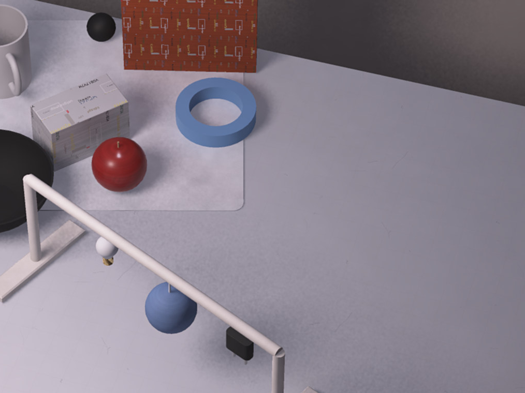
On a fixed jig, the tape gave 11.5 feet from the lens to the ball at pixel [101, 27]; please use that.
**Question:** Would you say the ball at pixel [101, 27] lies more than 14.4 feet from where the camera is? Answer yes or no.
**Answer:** No.

